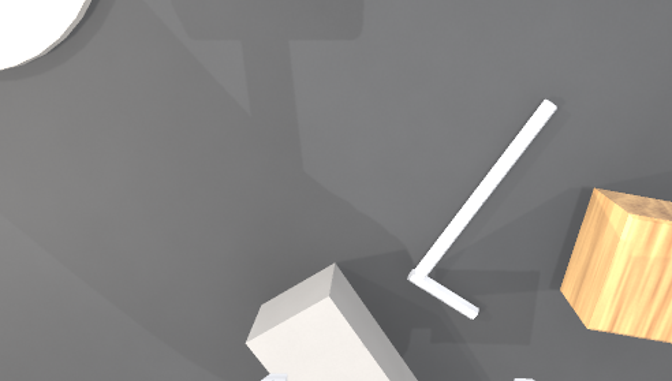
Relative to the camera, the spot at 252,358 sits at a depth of 21.3 centimetres.
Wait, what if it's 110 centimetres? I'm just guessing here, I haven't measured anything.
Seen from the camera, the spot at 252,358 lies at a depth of 21.3 centimetres.
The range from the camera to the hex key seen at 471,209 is 18.5 centimetres.
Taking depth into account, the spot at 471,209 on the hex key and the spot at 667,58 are 7.8 centimetres apart.
